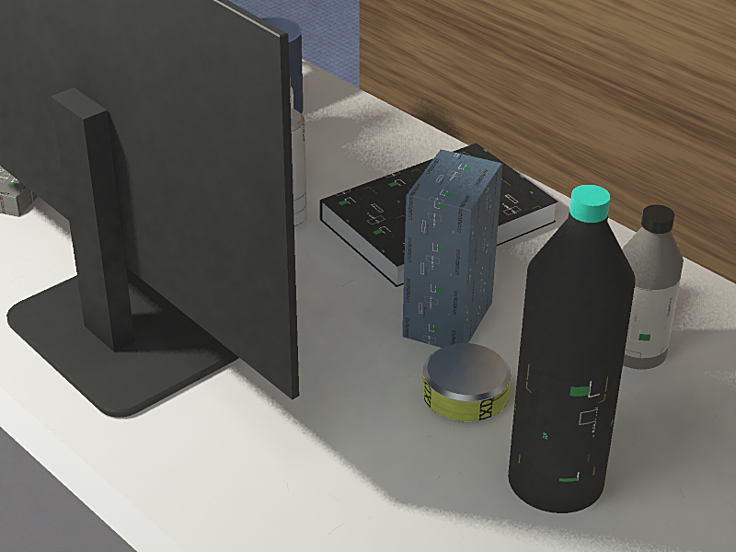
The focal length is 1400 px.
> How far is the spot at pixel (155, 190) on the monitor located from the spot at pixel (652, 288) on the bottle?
~0.482 m
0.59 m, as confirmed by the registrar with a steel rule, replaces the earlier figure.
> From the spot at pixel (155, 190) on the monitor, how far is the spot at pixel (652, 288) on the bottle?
0.59 m
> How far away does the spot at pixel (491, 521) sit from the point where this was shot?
~1.515 m
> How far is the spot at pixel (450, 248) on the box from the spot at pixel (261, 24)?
~0.493 m
